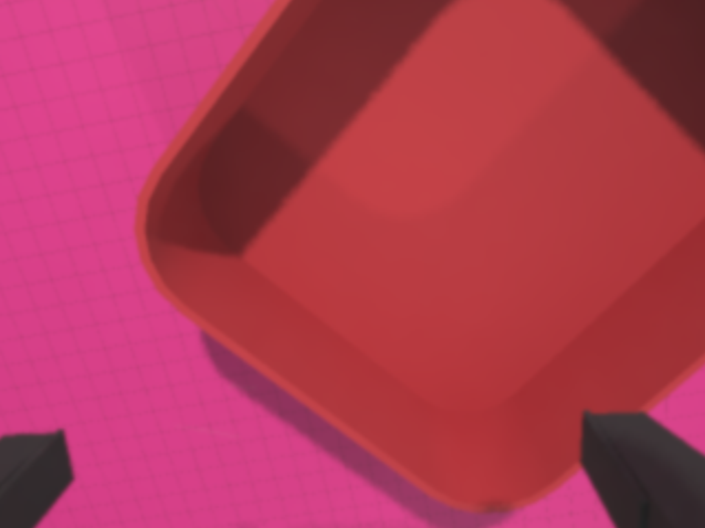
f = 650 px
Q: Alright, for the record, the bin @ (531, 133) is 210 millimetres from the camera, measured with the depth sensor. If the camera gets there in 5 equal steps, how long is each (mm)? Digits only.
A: 42
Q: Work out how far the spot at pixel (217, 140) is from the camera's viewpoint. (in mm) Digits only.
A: 214
